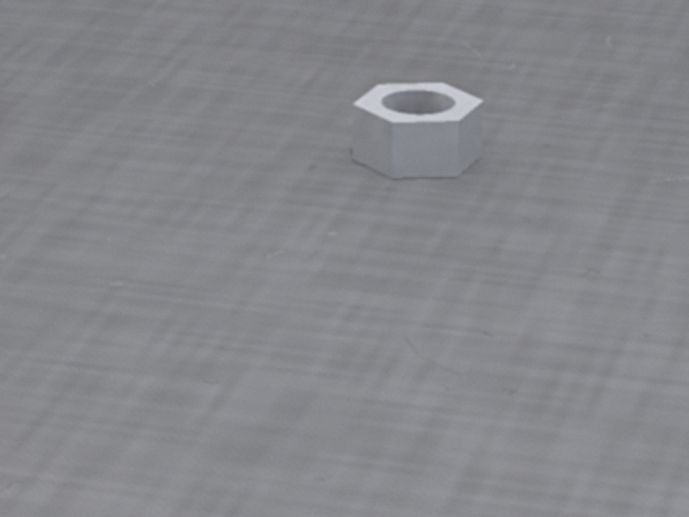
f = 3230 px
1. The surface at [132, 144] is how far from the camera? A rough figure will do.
29 in
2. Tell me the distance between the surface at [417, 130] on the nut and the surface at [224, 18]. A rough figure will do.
5 in
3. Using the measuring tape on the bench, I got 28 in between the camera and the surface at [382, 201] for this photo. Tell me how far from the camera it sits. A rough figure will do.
28 in
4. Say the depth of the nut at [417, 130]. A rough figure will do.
28 in
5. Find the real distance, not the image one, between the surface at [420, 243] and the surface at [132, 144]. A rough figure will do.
3 in
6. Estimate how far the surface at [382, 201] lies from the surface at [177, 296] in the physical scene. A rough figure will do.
3 in
